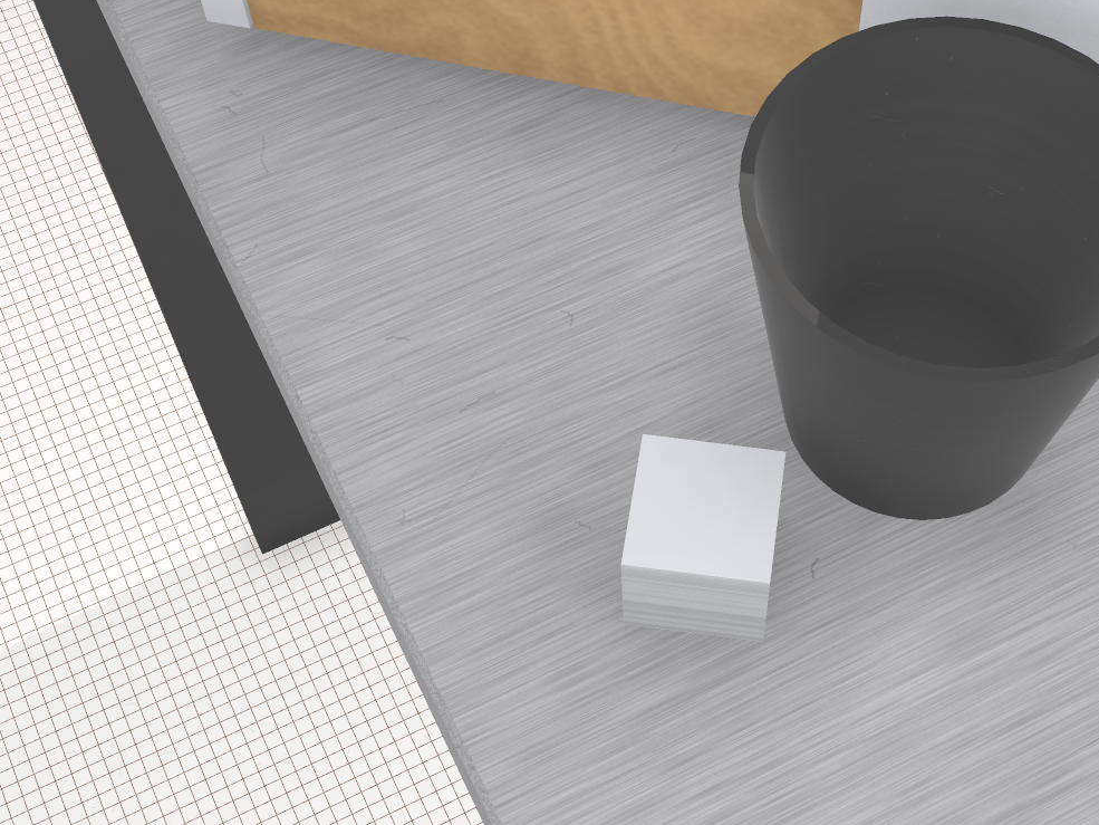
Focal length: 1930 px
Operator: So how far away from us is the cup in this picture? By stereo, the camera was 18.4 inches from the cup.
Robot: 18.4 inches
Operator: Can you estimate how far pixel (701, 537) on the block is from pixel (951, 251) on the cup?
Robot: 4.1 inches
